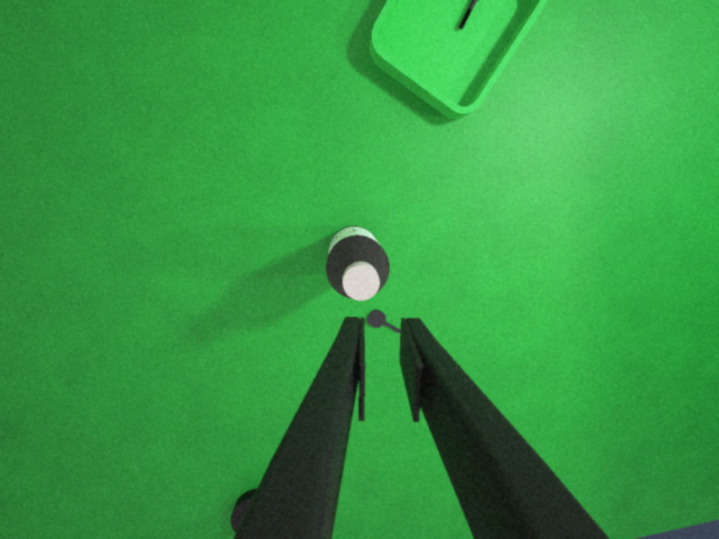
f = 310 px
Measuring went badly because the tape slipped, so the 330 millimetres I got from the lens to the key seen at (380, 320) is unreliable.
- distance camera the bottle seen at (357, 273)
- 252 millimetres.
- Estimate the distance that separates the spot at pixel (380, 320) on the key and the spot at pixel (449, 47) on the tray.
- 348 millimetres.
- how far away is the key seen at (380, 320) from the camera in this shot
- 438 millimetres.
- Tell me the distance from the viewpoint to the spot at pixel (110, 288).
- 410 millimetres.
